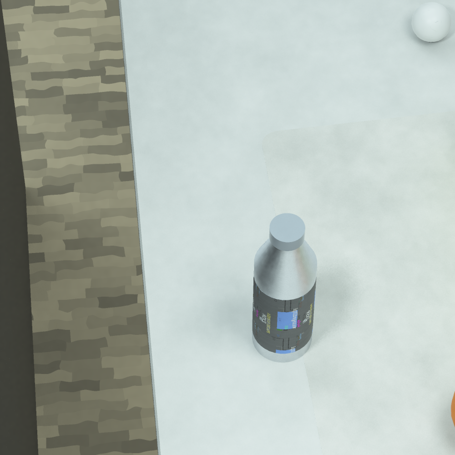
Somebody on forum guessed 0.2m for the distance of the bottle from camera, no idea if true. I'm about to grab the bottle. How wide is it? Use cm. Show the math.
Depth: about 173.6 cm
Edge pixels: (253, 286), (315, 288)
Apparent span = sqrt((315 - 253)^2 + (288 - 286)^2) = 62 px
Focal length: about 2010 px
True span = depth * apparent span / focal length = 173.6 * 62 / 2010 = 5.4 cm
